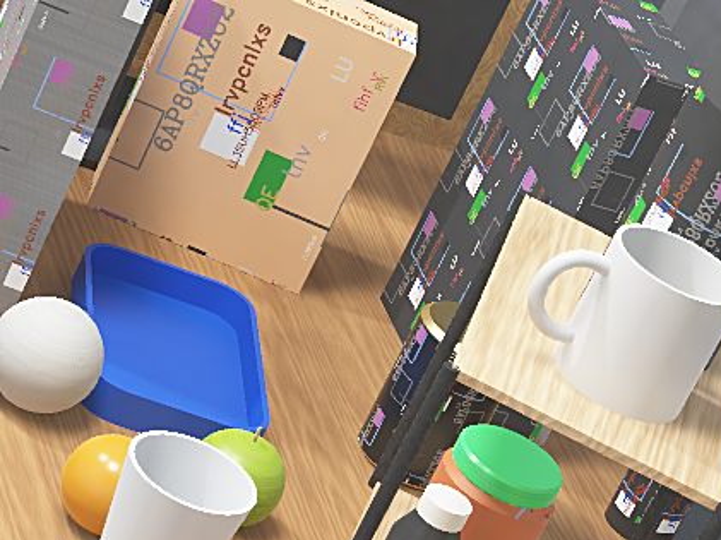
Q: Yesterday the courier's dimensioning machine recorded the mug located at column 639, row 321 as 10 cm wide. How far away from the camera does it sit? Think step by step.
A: Real span = 10.0 cm (given)
Endpoints: (543, 266), (707, 358)
Span in pixels = √((707 - 543)² + (358 - 266)²) = 188 px
Focal length ≈ 3200 px
Distance = focal length × real span / span in pixels = 3200 × 10.0 / 188 = 170.2 cm
